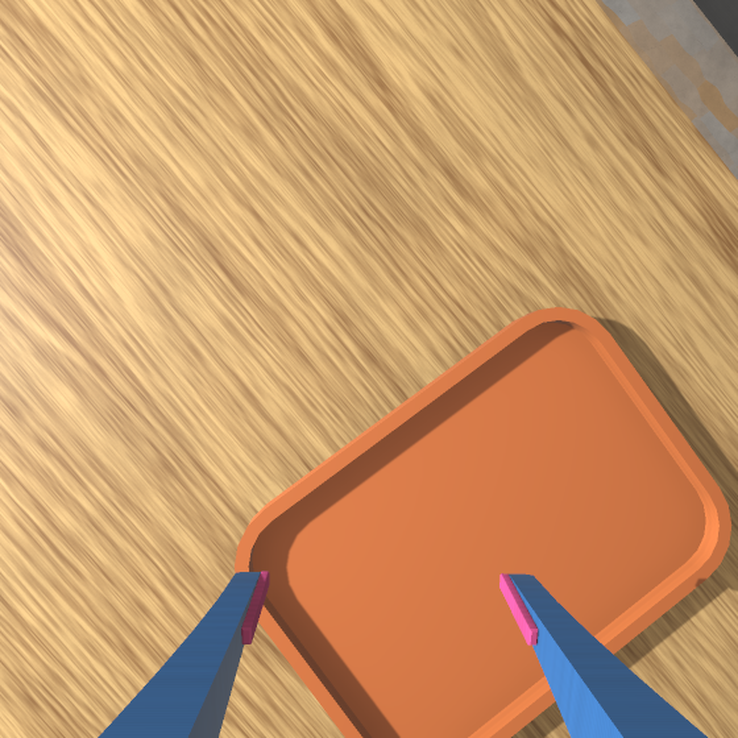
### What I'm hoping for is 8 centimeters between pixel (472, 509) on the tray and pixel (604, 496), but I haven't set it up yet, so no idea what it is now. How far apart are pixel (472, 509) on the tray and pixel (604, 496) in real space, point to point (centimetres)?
7 centimeters.

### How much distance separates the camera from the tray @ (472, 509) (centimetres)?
22.6 centimeters.

